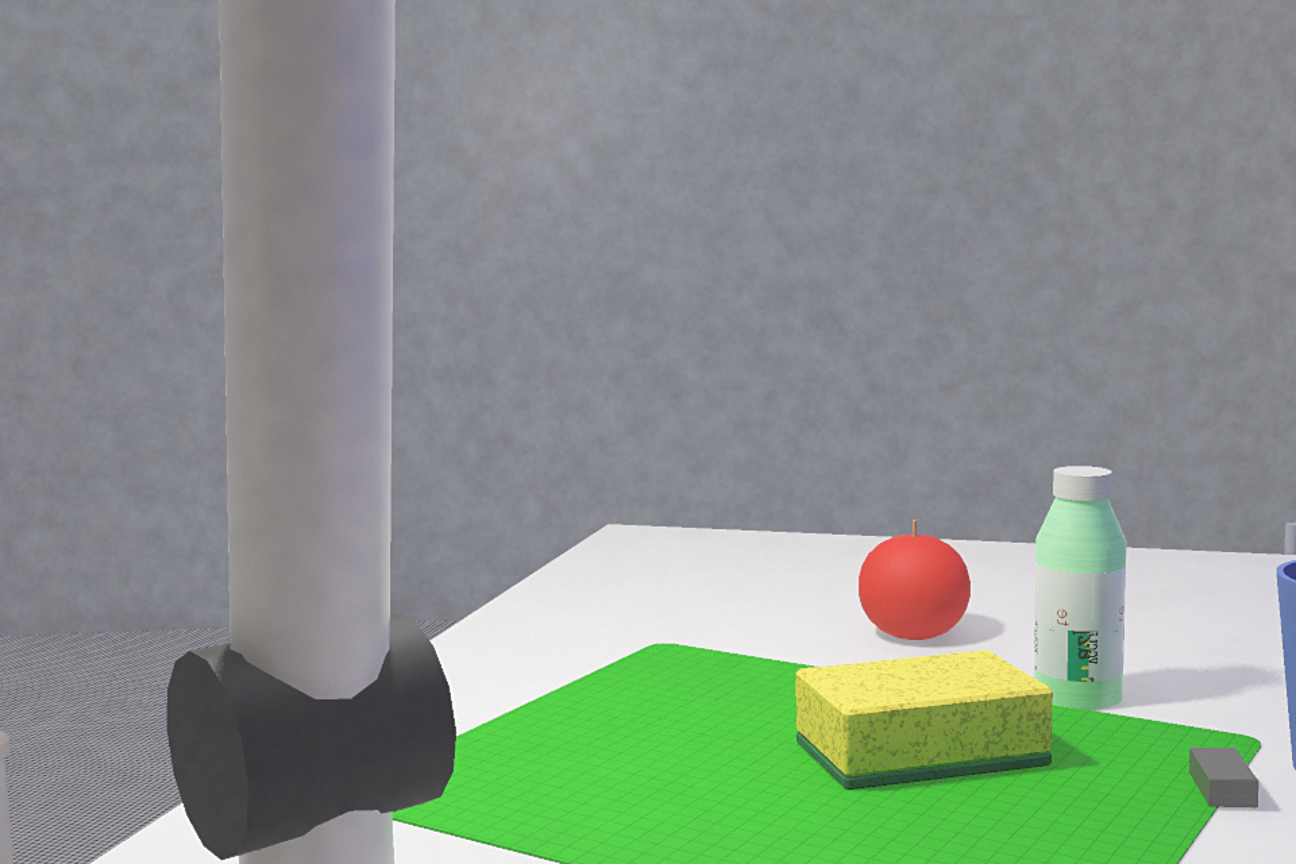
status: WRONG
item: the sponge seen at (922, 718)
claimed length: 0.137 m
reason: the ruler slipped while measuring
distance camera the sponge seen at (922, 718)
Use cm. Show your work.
Real span ~ 12.3 cm
Edge pixels: (798, 731), (1052, 706)
Span in pixels = sqrt((1052 - 798)**2 + (731 - 706)**2) = 255 px
Focal length ~ 1590 px
Depth = focal length * real span / span in pixels = 1590 * 12.3 / 255 = 76.7 cm
